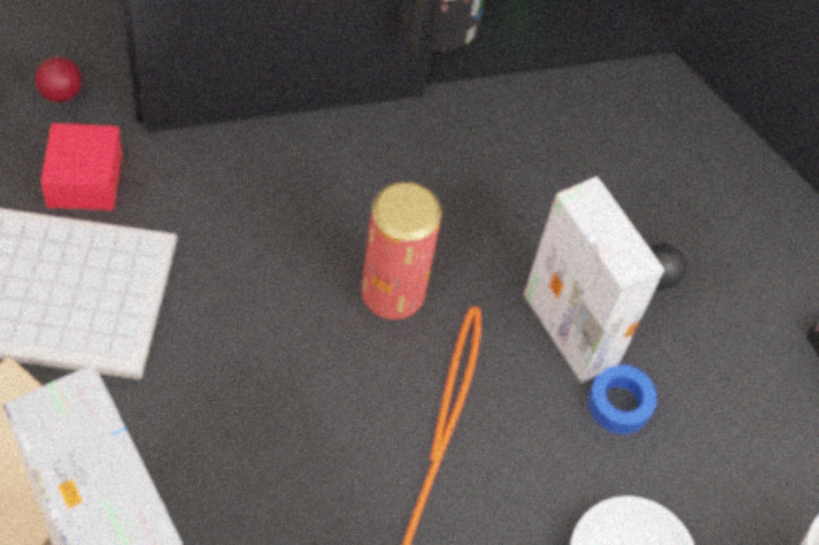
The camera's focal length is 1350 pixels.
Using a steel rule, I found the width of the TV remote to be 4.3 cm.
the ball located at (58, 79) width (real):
3.8 cm
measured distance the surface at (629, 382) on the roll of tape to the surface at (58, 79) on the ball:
55.9 cm
